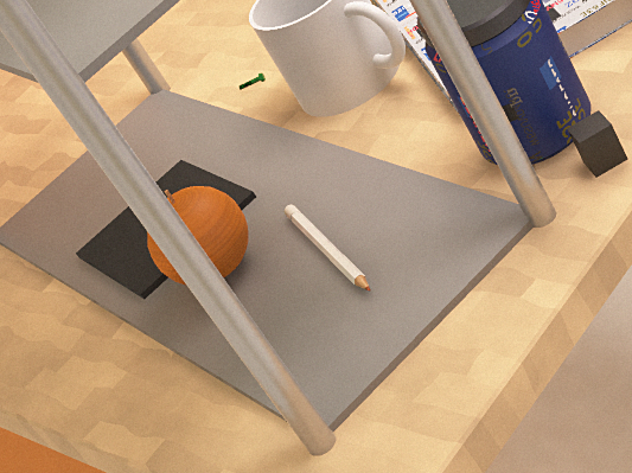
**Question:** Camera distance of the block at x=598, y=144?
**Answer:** About 861mm.

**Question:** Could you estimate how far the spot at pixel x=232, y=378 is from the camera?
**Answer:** About 889mm.

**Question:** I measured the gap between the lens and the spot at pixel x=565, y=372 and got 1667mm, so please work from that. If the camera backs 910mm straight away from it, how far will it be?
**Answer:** 2577mm.

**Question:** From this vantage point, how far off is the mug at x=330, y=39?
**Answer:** About 1038mm.

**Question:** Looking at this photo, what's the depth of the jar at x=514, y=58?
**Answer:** About 862mm.

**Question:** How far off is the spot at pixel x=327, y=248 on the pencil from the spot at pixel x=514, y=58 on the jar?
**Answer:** About 170mm.

